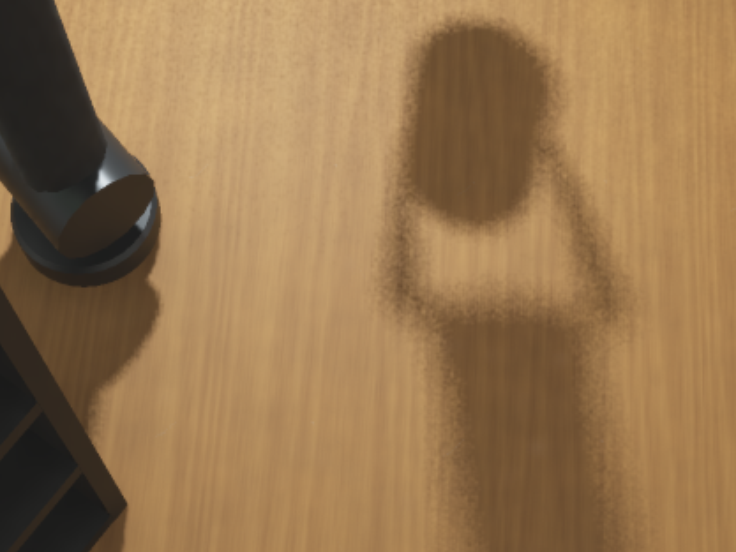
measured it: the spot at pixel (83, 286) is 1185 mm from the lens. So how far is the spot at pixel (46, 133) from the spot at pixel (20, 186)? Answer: 107 mm
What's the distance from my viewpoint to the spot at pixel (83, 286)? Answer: 1185 mm
